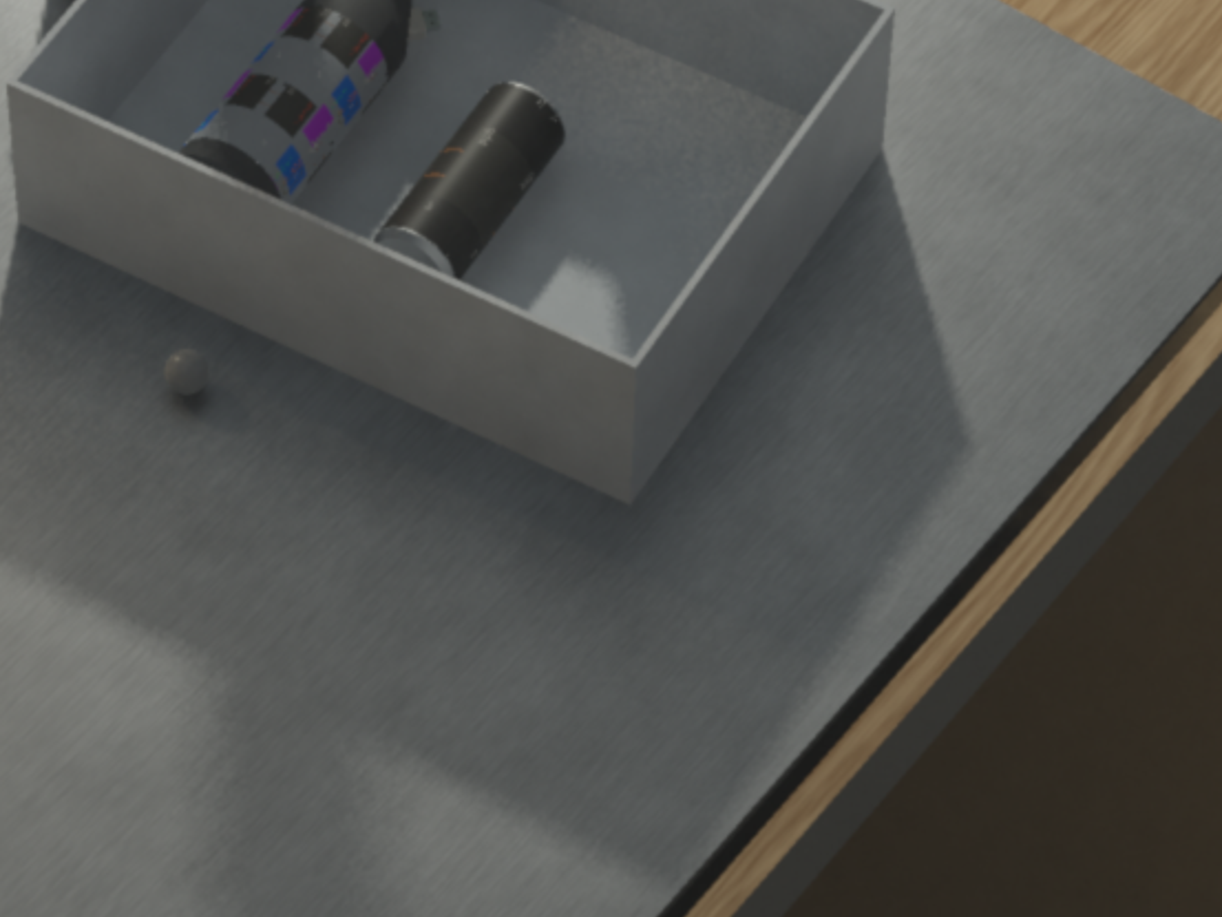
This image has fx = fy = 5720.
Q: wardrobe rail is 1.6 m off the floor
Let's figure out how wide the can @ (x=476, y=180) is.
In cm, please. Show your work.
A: Depth ≈ 322.4 cm
Endpoints: (440, 154), (512, 210)
Size in the image = √((512 − 440)² + (210 − 154)²) = 91 px
Physical size = depth × size in the image / focal length = 322.4 × 91 / 5720 = 5.1 cm
